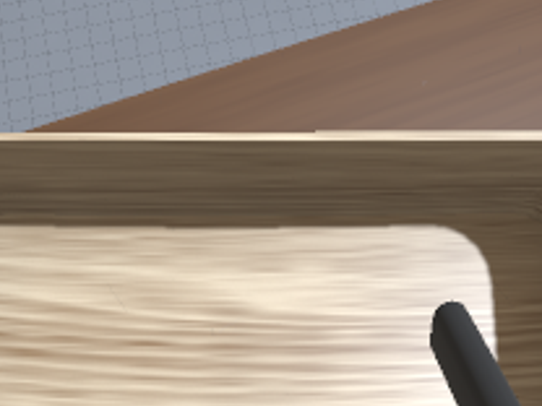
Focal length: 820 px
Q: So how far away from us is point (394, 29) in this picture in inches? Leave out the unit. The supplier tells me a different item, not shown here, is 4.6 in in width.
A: 13.9
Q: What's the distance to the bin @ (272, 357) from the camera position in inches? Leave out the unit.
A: 12
